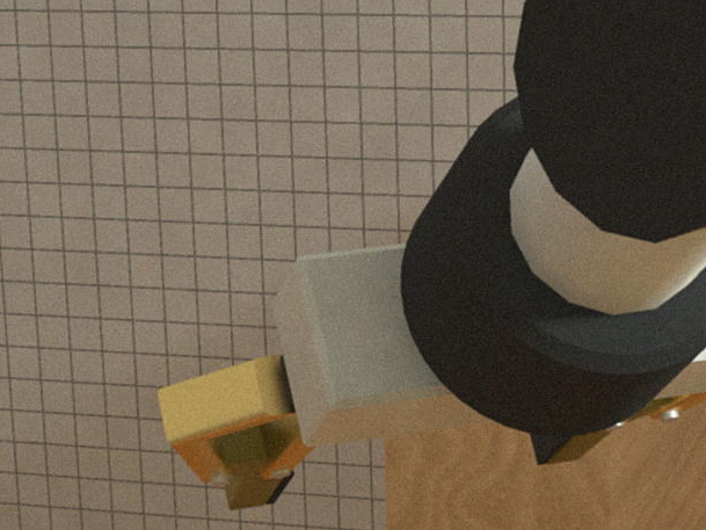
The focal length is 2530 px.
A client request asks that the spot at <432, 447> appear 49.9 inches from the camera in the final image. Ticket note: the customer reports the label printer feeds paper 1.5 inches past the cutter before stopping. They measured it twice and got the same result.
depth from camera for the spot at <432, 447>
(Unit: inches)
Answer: 52.7
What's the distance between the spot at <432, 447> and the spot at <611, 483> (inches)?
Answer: 3.8
